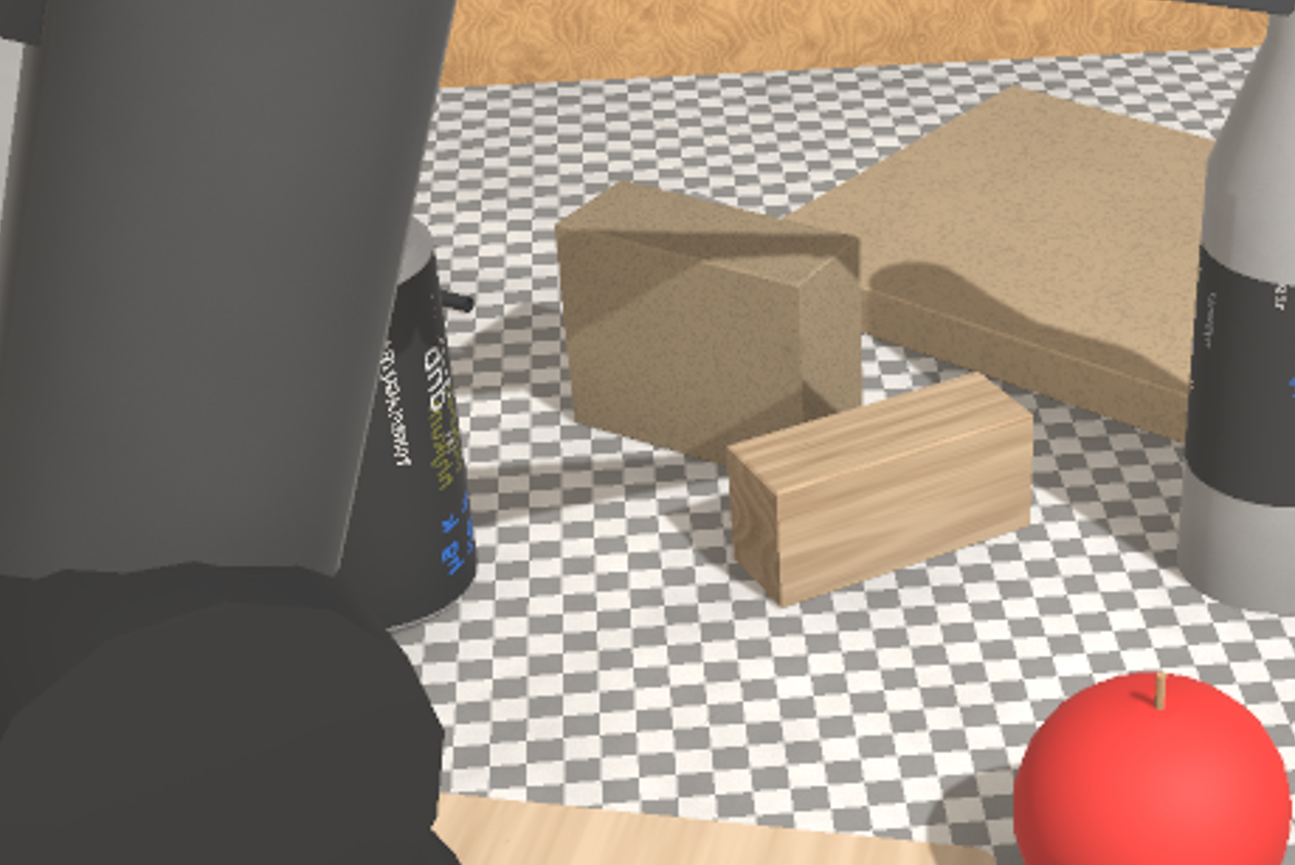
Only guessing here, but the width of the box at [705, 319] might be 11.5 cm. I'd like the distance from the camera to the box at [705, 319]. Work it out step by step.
Actual size ≈ 10.5 cm
Edges: (564, 296), (860, 367)
Size in pixels = √((860 − 564)² + (367 − 296)²) = 304 px
Focal length ≈ 2310 px
Distance from the camera = focal length × actual size ÷ size in pixels = 2310 × 10.5 ÷ 304 = 79.8 cm
